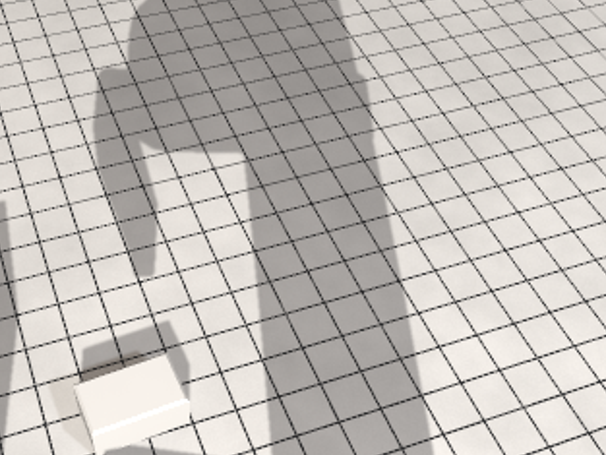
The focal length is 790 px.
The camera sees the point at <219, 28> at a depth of 487 mm.
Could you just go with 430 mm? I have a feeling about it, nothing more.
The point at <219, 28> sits 487 mm from the camera.
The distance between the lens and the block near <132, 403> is 296 mm.
